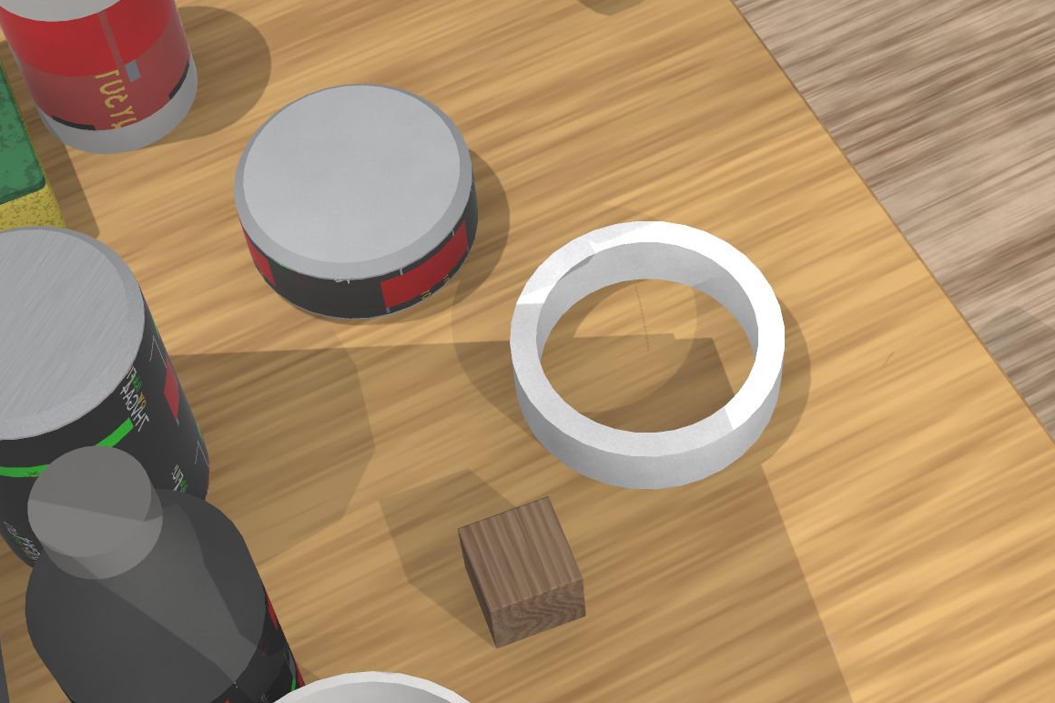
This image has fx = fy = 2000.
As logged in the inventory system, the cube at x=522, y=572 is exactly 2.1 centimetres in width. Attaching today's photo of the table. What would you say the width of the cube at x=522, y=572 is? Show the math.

Real size = 2.1 cm (your figure)
Answer: 2.1 cm
